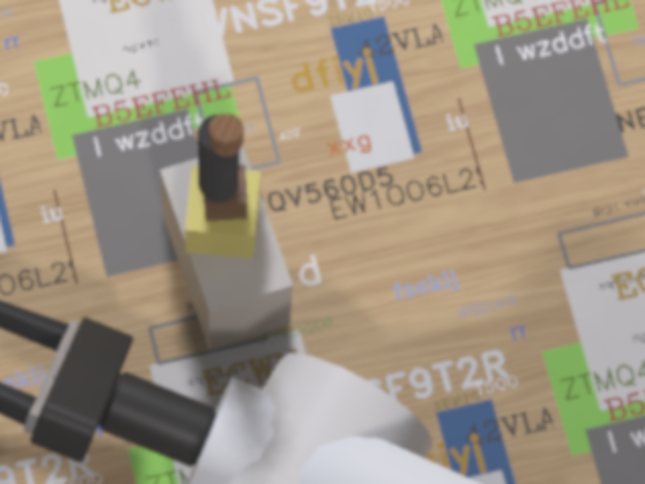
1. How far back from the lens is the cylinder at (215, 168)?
approx. 2 metres
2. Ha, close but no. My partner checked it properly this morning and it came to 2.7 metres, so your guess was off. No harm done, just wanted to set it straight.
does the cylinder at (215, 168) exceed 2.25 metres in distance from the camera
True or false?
true
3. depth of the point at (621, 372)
approx. 2.96 metres
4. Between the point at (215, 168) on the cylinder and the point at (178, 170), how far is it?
approx. 0.19 metres
